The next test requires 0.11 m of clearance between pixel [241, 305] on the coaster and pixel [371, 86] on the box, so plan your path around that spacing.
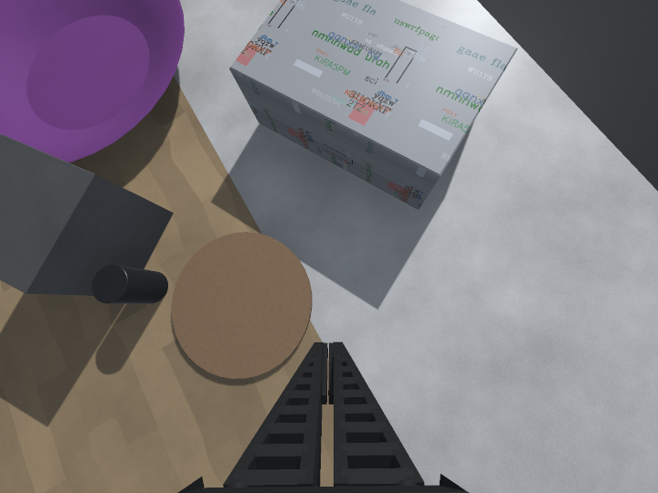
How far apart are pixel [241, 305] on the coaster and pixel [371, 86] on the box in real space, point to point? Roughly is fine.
0.15 m.
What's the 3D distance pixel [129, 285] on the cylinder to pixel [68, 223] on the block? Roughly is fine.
0.04 m.
